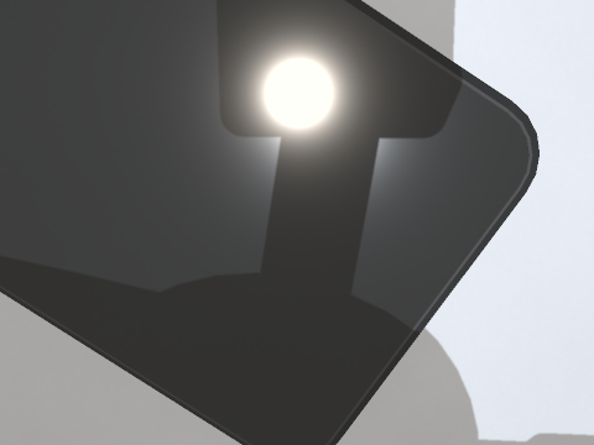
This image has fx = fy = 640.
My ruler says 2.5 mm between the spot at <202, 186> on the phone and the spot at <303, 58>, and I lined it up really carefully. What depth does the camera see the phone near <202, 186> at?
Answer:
about 10 centimeters
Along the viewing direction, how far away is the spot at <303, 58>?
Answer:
about 9.5 centimeters
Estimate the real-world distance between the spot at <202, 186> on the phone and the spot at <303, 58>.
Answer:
Roughly 2.5 centimeters. The 2.5 mm figure must have the wrong number or unit.
